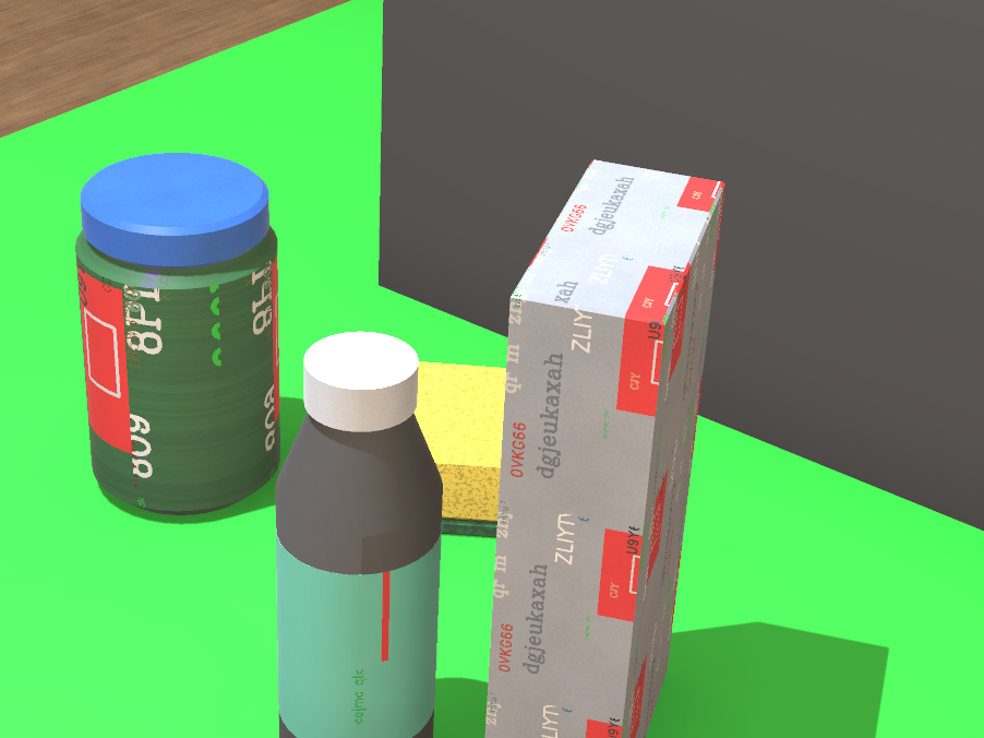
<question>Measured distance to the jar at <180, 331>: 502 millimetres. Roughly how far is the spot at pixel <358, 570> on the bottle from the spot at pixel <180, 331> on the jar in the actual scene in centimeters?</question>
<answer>12.1 centimetres.</answer>
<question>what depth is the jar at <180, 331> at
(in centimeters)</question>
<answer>50.2 centimetres.</answer>
